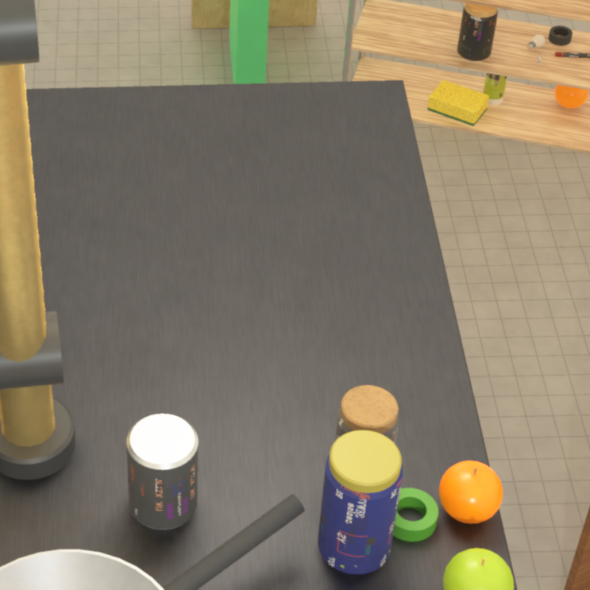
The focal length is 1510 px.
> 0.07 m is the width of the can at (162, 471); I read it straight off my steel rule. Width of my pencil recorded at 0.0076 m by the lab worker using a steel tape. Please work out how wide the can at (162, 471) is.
0.07 m.
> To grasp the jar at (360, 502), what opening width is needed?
0.07 m.
